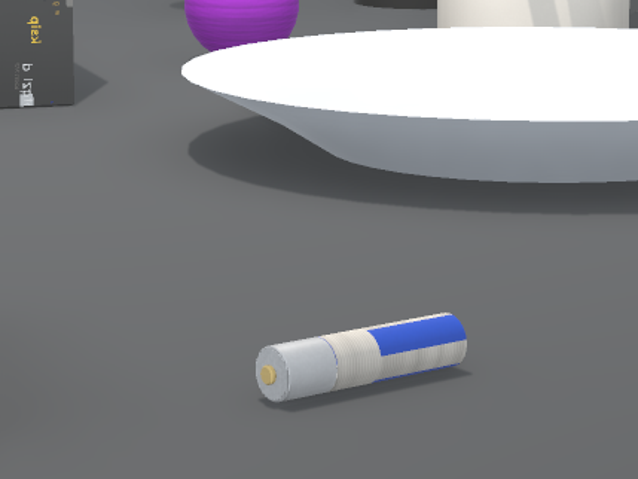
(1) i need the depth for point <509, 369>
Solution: 501 millimetres
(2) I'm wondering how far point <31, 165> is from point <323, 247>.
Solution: 145 millimetres
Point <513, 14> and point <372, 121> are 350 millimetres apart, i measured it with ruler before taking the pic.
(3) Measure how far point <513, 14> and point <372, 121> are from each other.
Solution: 350 millimetres
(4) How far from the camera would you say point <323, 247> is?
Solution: 625 millimetres
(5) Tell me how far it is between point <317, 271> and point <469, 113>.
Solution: 227 millimetres
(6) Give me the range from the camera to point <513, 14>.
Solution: 1026 millimetres
